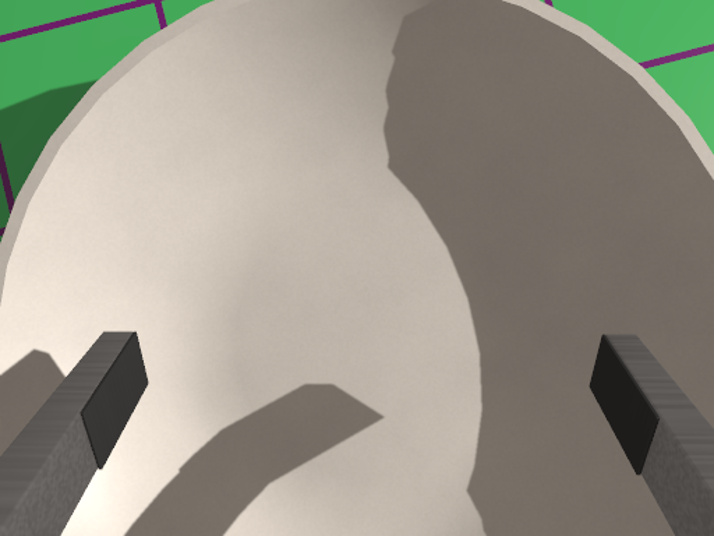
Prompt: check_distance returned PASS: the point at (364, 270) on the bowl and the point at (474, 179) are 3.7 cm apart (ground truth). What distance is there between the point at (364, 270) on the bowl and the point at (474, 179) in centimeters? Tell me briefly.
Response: 3.7 cm

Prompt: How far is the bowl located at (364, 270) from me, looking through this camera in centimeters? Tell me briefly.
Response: 14.3 cm.

